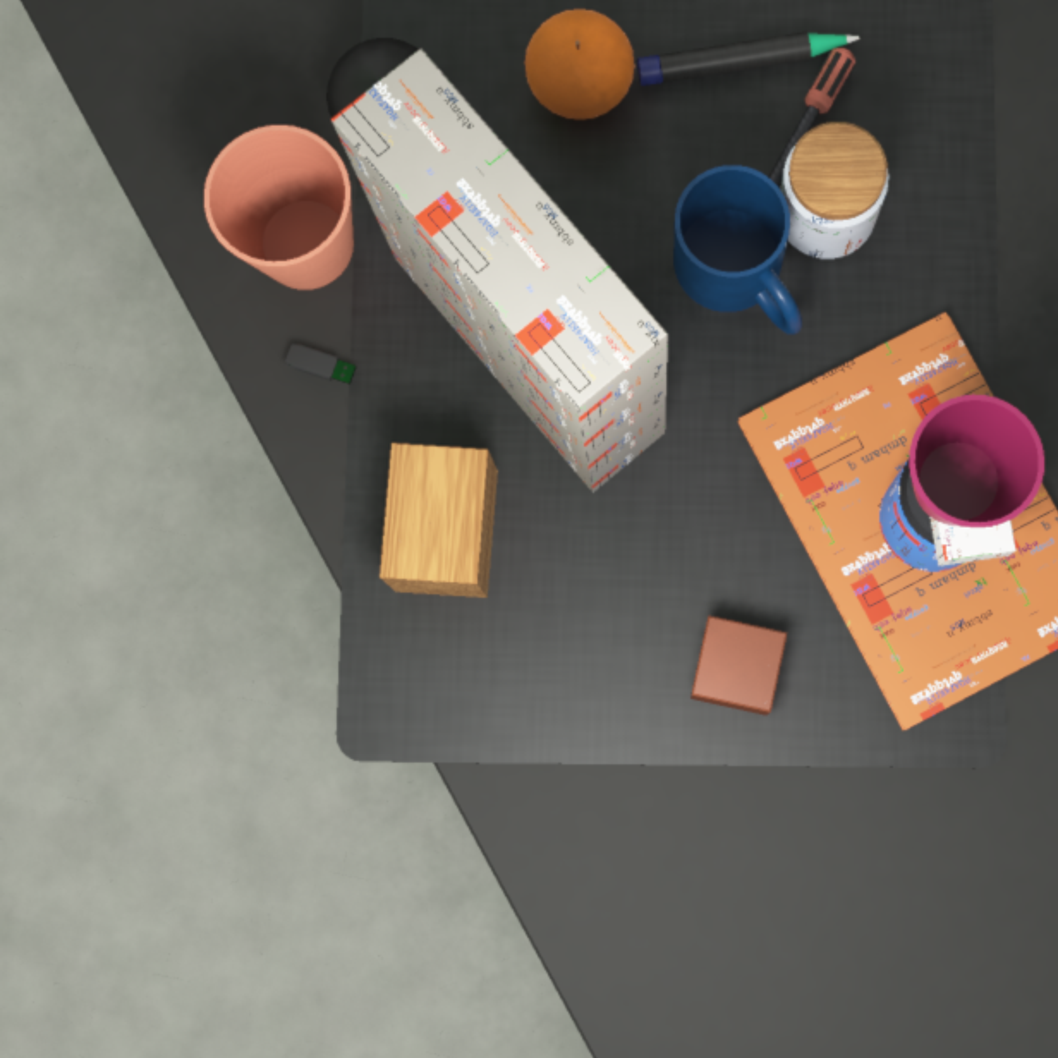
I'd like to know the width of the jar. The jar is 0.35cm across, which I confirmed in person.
About 6cm, going by the photo. Is 0.35cm a typo?
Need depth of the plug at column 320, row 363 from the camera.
Estimated at 142cm.
